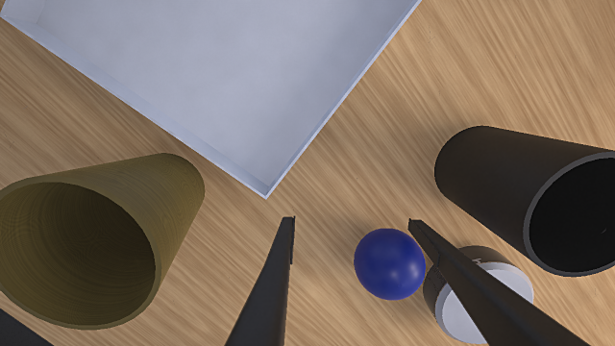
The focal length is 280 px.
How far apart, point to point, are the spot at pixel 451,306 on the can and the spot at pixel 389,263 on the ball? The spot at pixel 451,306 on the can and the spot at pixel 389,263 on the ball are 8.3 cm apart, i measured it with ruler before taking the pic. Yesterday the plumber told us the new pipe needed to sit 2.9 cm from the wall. Straight line: 8.3 cm.
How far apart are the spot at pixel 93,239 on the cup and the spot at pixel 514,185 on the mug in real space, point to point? I get 26.3 cm.
